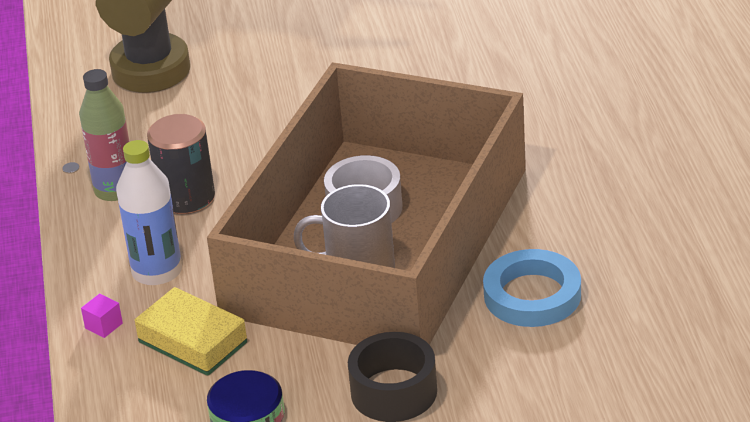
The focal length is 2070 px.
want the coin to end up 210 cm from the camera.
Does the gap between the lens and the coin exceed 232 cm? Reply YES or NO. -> YES
